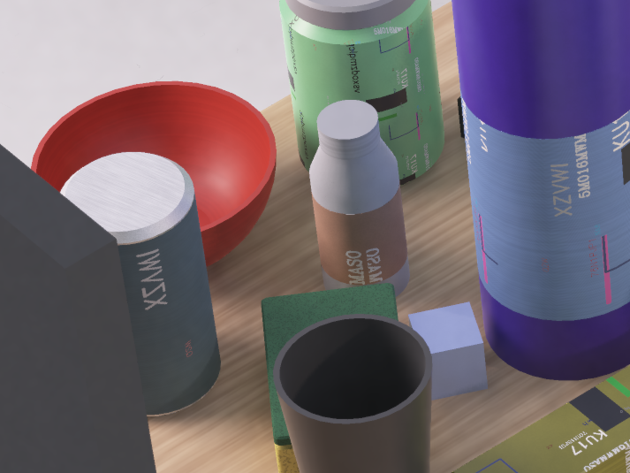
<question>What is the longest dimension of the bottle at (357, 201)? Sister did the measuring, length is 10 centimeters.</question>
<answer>10 centimeters.</answer>
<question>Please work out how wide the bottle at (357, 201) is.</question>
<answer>4 centimeters.</answer>
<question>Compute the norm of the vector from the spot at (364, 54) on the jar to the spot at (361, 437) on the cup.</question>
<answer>29 centimeters.</answer>
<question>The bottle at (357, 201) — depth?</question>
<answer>225 centimeters.</answer>
